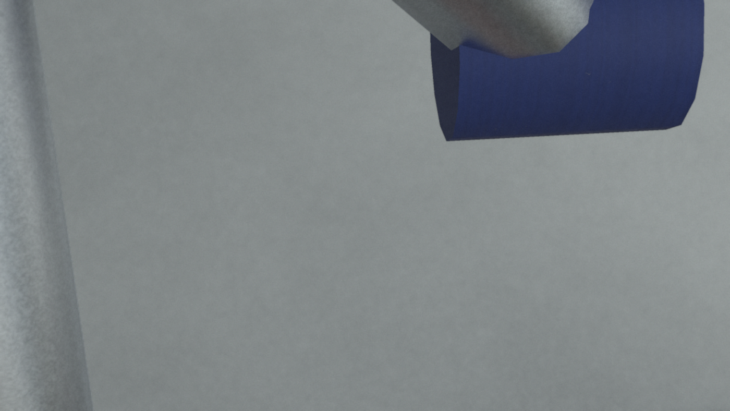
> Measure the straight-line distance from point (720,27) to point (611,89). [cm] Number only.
39.1
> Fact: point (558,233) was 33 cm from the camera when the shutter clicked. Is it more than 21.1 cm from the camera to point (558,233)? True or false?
true
